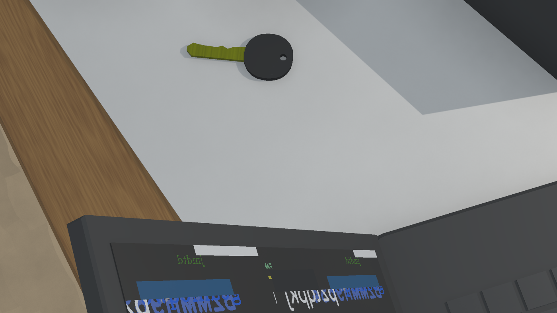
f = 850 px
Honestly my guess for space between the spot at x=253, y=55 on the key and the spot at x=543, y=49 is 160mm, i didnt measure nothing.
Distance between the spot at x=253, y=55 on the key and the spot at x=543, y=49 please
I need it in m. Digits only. 0.161
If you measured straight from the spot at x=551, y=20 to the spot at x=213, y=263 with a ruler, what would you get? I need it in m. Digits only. 0.243
